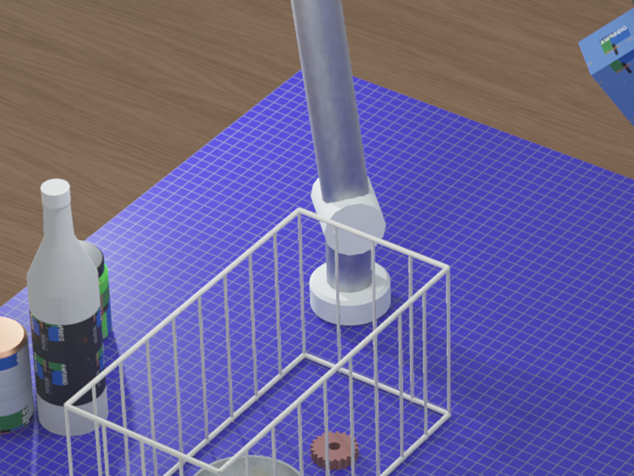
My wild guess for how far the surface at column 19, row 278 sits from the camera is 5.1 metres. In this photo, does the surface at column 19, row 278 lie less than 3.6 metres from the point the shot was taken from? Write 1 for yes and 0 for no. 0
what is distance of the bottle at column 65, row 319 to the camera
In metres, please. 4.1
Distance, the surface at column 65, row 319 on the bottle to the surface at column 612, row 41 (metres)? 0.7
